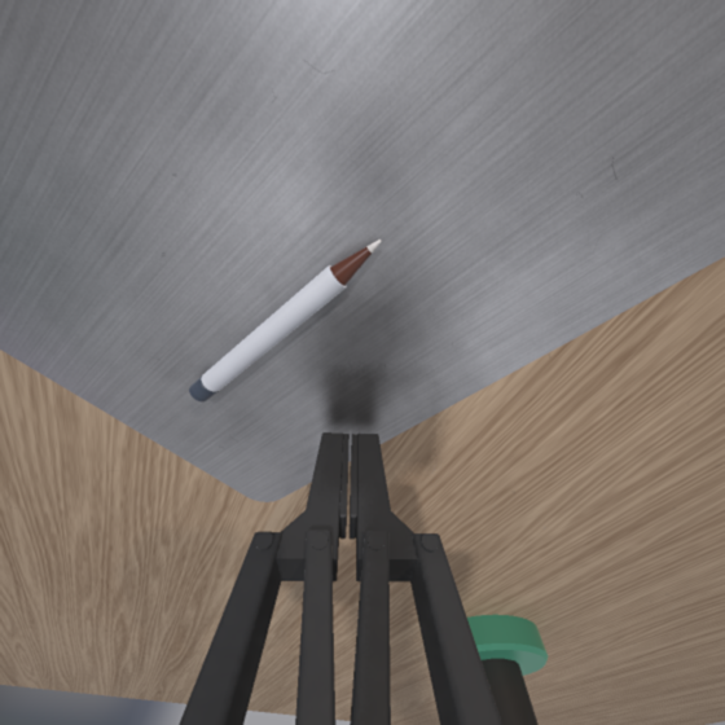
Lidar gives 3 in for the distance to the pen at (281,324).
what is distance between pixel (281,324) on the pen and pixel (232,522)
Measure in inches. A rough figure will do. 4 in
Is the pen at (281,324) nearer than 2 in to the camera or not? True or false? False
